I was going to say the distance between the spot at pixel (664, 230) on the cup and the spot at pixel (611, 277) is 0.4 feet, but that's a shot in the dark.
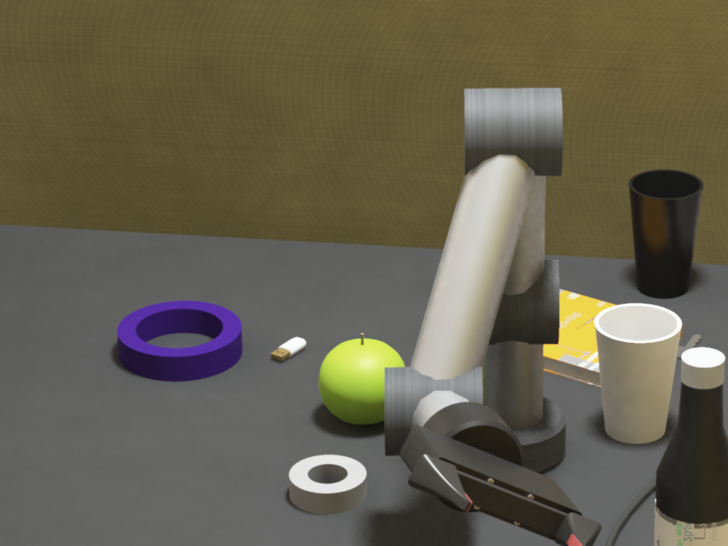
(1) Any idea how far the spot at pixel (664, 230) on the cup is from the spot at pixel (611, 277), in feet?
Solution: 0.3
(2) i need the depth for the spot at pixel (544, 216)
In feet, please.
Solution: 7.5
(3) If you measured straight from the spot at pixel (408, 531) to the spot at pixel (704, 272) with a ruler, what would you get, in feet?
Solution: 1.7
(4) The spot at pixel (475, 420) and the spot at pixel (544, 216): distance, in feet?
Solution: 0.7
